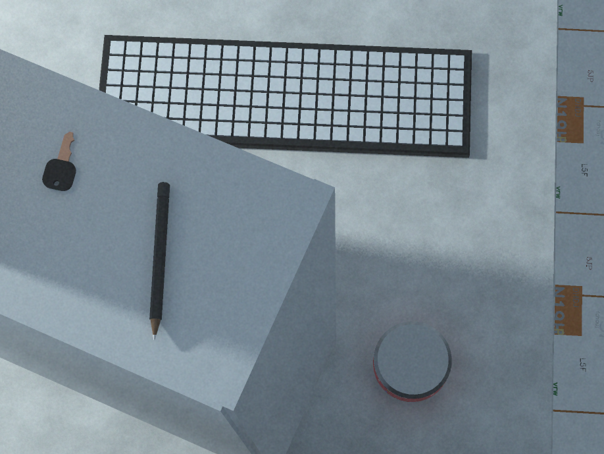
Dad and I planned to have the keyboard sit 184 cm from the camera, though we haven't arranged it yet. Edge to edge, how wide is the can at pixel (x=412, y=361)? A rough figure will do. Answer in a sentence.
Measured across, the can at pixel (x=412, y=361) comes to 8 cm.
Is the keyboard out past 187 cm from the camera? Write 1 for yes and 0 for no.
0
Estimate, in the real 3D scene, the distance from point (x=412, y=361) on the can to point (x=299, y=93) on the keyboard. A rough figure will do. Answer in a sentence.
The segment joining point (x=412, y=361) on the can and point (x=299, y=93) on the keyboard has a length of 34 cm.
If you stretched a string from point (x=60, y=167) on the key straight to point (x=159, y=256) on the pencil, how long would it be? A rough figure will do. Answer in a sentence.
The vector from point (x=60, y=167) on the key to point (x=159, y=256) on the pencil has a length of 9 cm.
